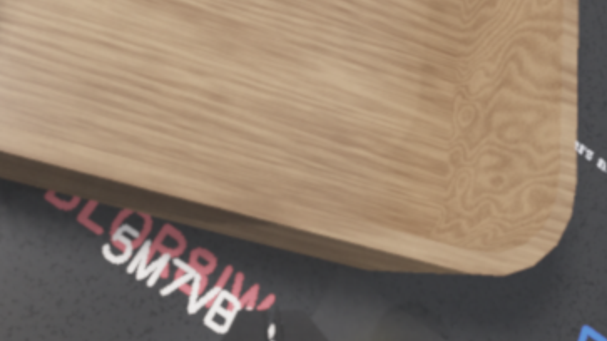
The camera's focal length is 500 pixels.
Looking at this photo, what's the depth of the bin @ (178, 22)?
About 21.3 cm
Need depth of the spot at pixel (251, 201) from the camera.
About 14.7 cm
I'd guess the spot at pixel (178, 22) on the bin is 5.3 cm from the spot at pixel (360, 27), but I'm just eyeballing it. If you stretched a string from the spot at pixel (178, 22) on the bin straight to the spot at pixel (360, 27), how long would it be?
About 9.2 cm
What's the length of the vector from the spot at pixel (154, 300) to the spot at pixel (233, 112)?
About 8.5 cm
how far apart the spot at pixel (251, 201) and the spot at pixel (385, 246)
About 4.5 cm
